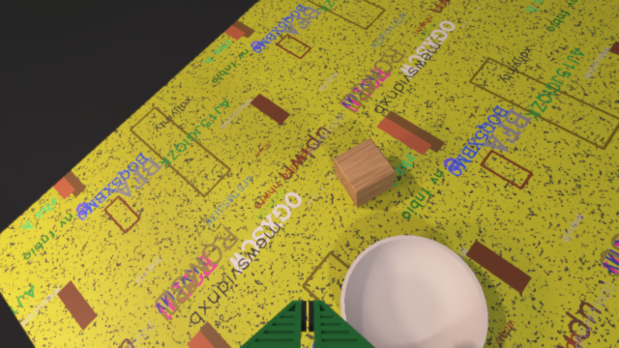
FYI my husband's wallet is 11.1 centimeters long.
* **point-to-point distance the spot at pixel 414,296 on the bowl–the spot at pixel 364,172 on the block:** 11 centimeters
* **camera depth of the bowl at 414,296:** 28.5 centimeters
